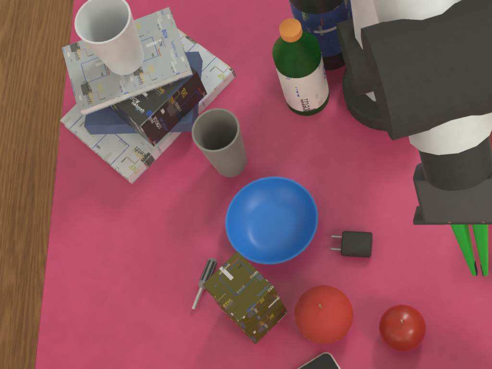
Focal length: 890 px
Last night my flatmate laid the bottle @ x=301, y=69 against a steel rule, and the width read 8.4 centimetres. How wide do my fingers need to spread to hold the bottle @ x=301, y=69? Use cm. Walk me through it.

Actual size = 8.4 cm (as stated)
There's nothing to calculate: the width is 8.4 cm.
